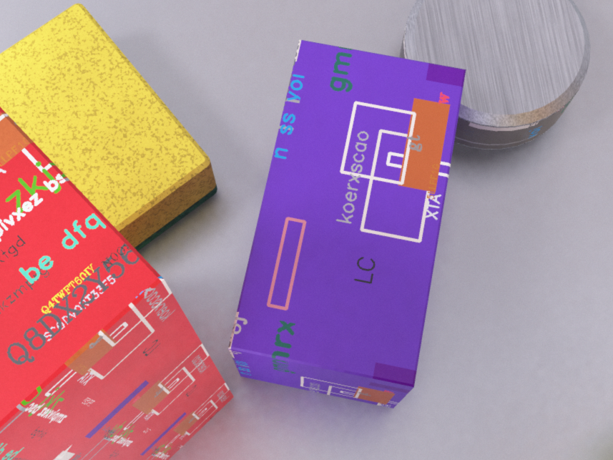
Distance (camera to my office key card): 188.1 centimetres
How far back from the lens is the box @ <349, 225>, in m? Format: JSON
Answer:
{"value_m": 0.339}
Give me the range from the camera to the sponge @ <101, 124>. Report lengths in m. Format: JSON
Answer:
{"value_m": 0.39}
